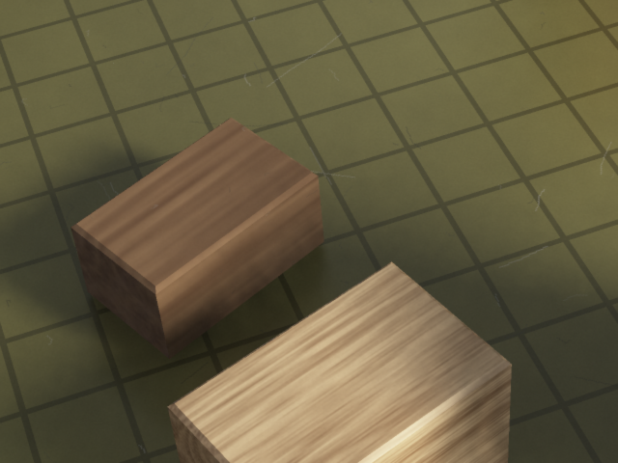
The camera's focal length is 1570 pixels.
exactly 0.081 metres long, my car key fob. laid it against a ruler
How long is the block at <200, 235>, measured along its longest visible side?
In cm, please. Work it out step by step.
Distance ≈ 43.5 cm
Edges: (104, 305), (295, 160)
Span in the image = √((295 − 104)² + (305 − 160)²) = 240 px
Real span = distance × span in the image / focal length = 43.5 × 240 / 1570 = 6.6 cm
